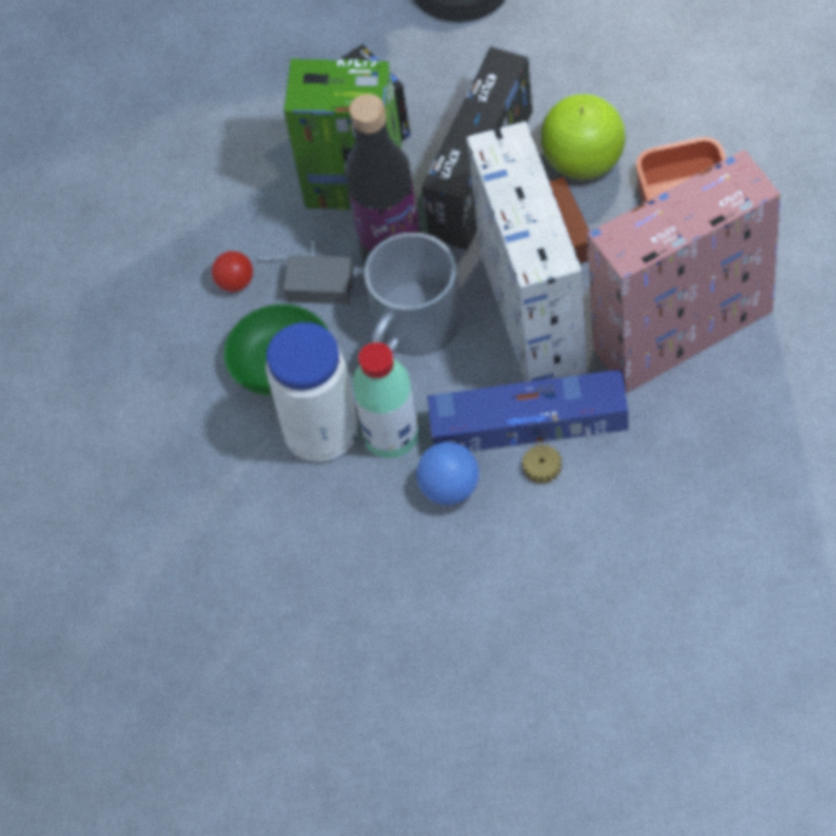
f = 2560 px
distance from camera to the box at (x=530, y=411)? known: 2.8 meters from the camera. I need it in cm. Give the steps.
Distance = 280.0 cm (given)
There's nothing to calculate: the depth is 280.0 cm.
